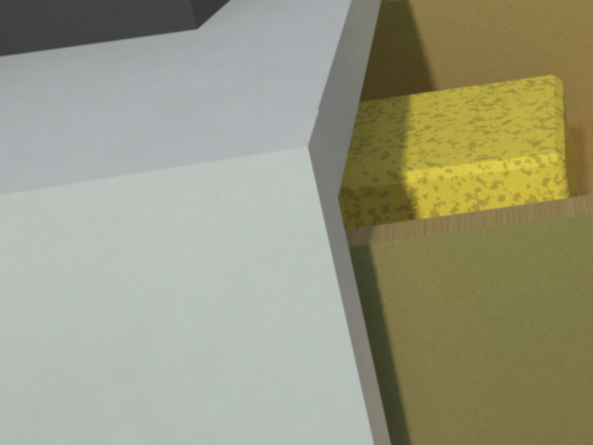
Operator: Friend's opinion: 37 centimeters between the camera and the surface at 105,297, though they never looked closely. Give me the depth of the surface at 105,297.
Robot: 20.5 centimeters
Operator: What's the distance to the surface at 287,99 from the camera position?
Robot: 21.5 centimeters
